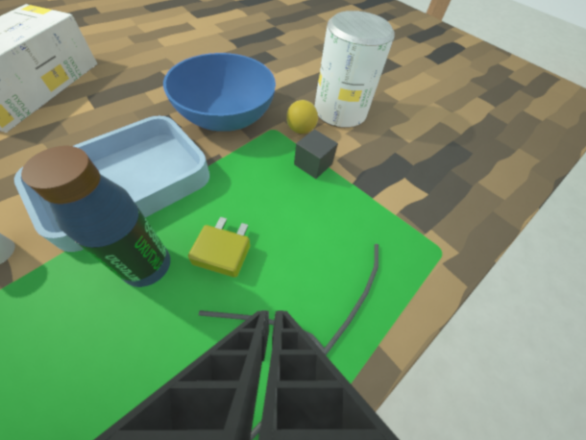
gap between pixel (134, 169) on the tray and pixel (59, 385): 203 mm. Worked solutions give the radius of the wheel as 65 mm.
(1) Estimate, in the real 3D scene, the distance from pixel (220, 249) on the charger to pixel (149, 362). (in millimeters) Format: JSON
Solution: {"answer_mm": 99}
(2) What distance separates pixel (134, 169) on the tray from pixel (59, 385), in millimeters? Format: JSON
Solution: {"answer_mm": 203}
